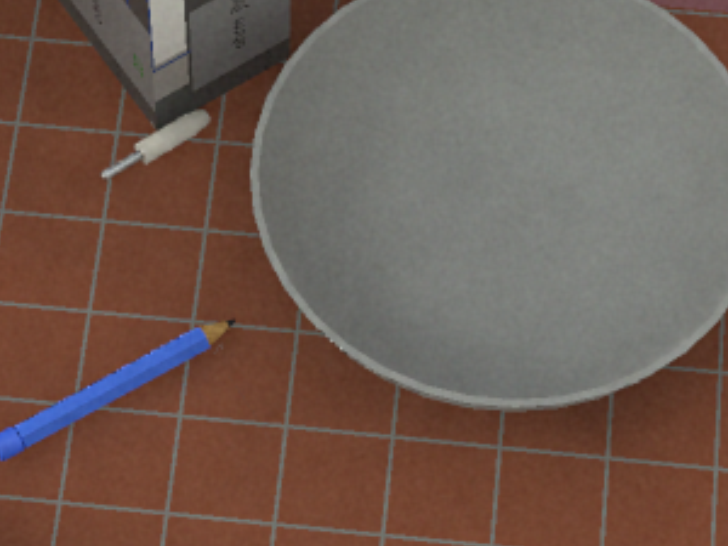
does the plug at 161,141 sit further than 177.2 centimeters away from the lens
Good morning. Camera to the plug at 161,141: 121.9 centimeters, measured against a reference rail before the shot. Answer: Nope.
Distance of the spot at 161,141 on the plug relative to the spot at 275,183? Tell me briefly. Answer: Straight line: 7.2 centimeters.
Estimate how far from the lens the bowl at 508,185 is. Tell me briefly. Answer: 121.8 centimeters.
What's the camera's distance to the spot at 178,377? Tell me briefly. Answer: The depth is 117.9 centimeters.
